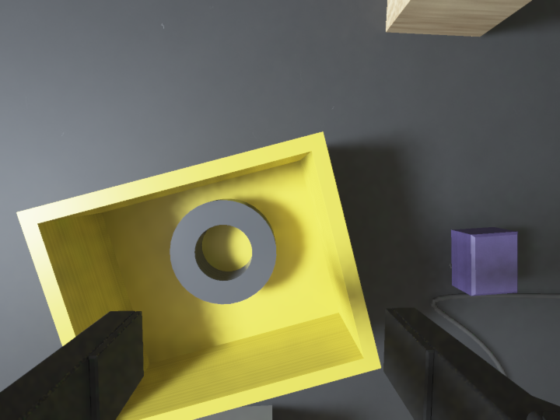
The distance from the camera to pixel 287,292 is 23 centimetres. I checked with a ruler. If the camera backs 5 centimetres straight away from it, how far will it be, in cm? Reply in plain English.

Going by the figure you gave, it's 28 centimetres.

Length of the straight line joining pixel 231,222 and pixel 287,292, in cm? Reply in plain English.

I get 7.1 centimetres.

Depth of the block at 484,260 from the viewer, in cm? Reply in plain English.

It's 21 centimetres away.

